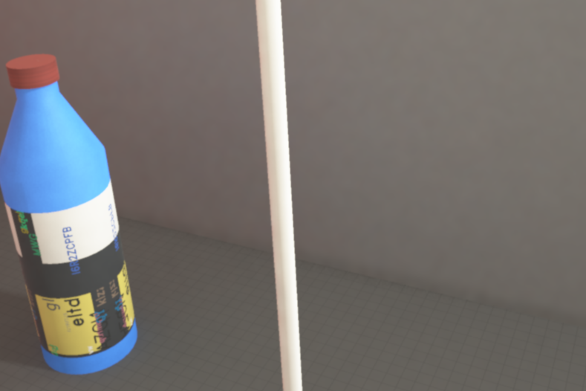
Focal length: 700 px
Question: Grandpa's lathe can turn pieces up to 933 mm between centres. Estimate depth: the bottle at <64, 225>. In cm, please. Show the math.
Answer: True size ≈ 22.5 cm
Edge pixels: (24, 55), (102, 368)
Apparent size = √((102 − 24)² + (368 − 55)²) = 323 px
Distance from the camera = focal length × true size ÷ apparent size = 700 × 22.5 ÷ 323 = 48.8 cm
